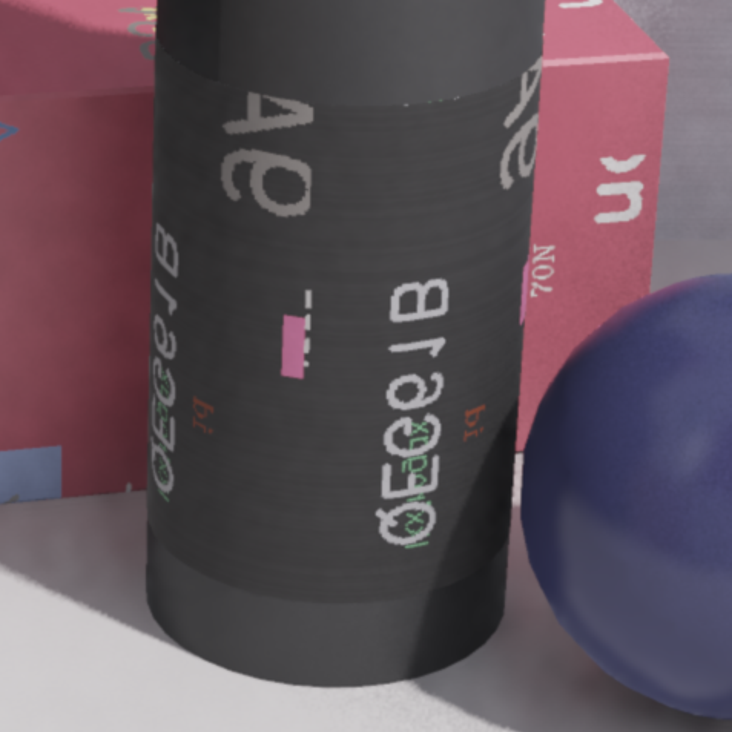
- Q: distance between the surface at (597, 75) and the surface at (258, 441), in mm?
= 99
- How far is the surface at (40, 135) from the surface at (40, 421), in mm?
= 51
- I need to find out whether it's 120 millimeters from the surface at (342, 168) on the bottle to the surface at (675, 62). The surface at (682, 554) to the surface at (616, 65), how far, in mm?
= 112
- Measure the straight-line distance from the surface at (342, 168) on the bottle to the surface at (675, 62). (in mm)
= 190
